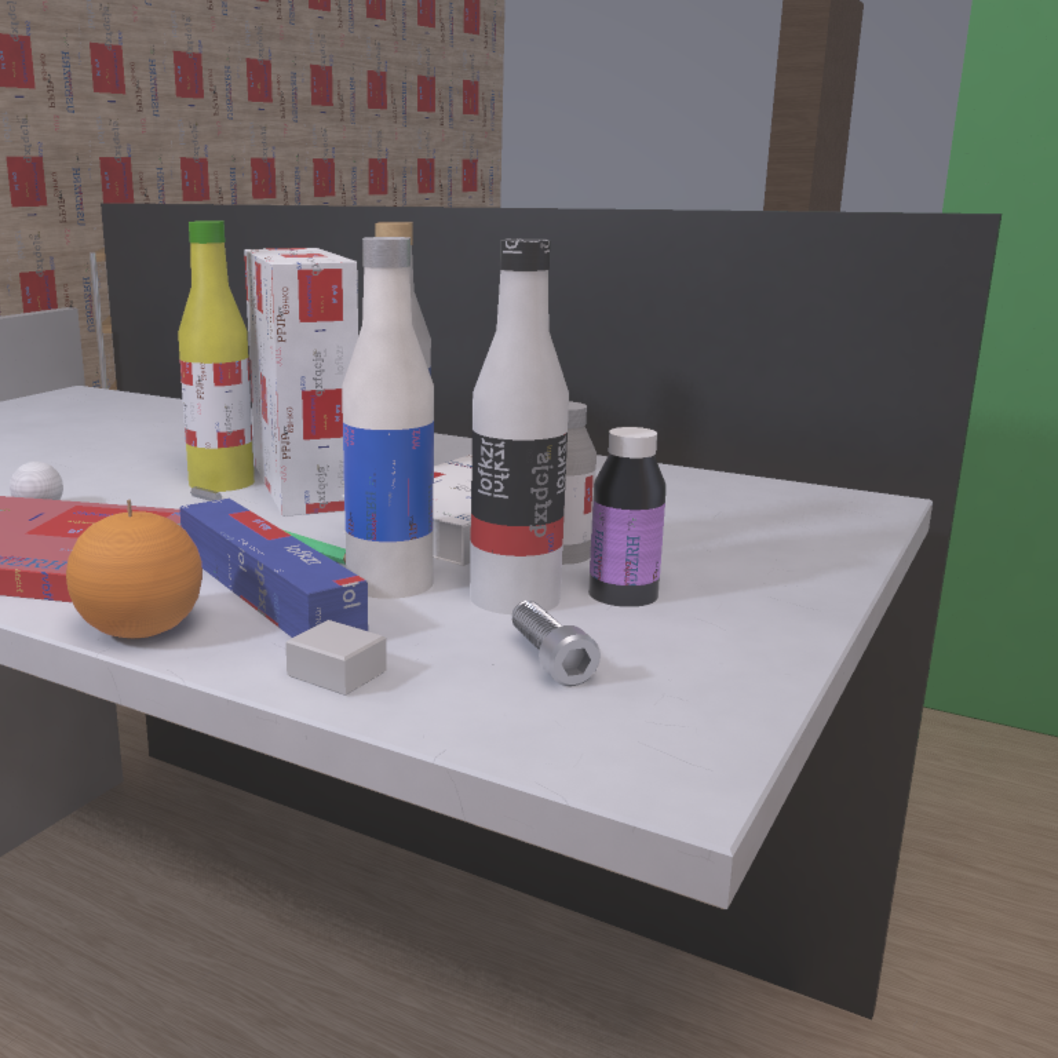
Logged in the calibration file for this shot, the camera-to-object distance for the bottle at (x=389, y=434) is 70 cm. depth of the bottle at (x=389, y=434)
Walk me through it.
Distance from the camera = 70.0 cm (from the question)
Answer: 70.0 cm
